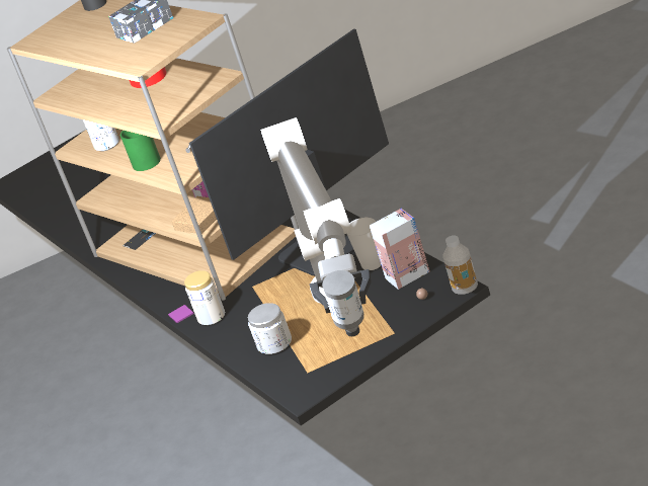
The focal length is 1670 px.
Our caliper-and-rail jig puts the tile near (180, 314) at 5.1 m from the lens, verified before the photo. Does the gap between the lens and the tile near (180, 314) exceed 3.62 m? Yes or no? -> yes
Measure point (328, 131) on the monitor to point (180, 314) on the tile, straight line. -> 0.72 m
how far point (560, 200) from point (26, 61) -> 2.38 m
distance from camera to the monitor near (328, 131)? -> 5.07 m
